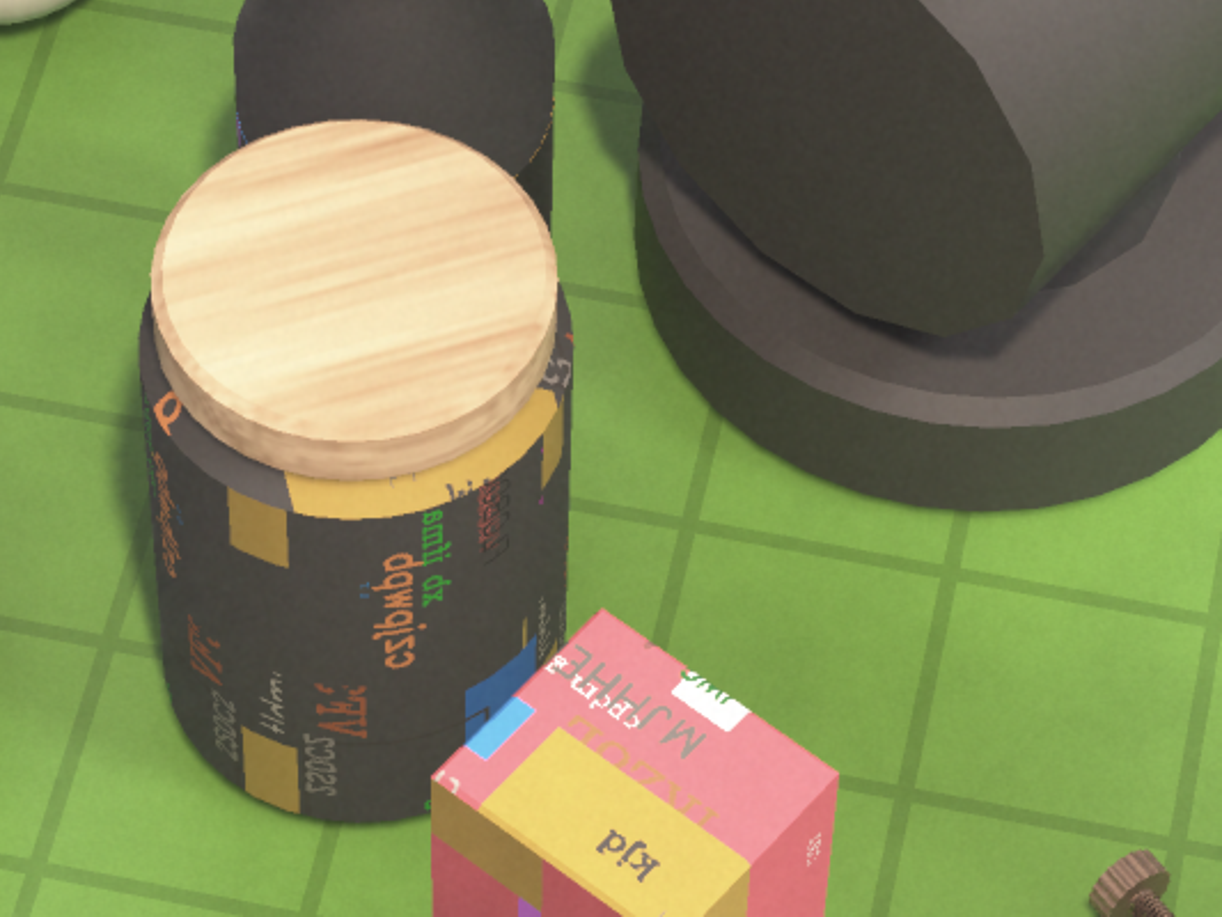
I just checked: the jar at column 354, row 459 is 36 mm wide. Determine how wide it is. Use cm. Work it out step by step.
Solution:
True span ~ 3.6 cm (from the question)
No estimate is needed, so the answer is 3.6 cm.
